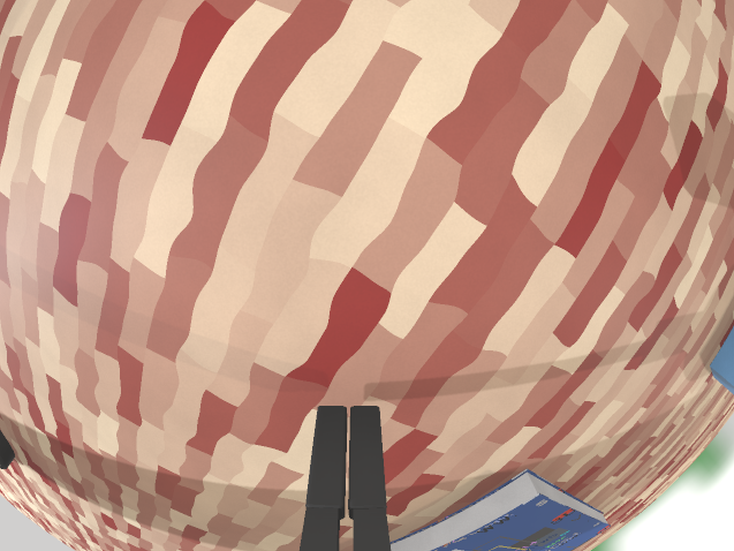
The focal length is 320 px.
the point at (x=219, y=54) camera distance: 6.6 cm.
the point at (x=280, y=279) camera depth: 9 cm.
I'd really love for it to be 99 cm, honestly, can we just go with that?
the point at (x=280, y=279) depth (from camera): 9 cm.
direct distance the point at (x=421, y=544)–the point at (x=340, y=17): 24.6 cm.
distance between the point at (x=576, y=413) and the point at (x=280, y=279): 14.7 cm.
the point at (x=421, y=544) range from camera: 14.5 cm.
